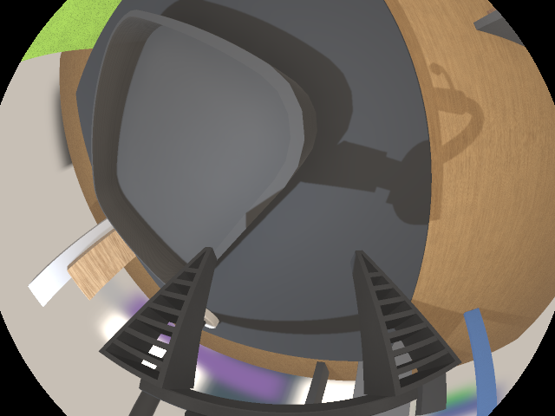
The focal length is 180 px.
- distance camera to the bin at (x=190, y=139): 15.1 cm
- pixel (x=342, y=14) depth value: 6.9 cm
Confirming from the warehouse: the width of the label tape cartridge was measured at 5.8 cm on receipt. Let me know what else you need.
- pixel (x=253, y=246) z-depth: 19.3 cm
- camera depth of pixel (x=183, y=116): 14.2 cm
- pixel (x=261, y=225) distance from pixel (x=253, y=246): 3.2 cm
